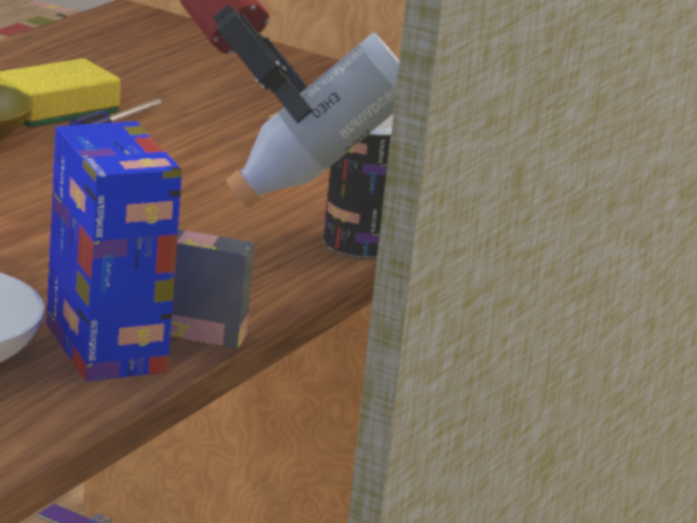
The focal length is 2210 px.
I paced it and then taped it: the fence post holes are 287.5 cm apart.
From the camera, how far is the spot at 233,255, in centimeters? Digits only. 169.3
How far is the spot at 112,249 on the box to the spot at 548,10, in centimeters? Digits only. 51.9
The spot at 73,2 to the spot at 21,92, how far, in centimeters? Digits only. 258.5
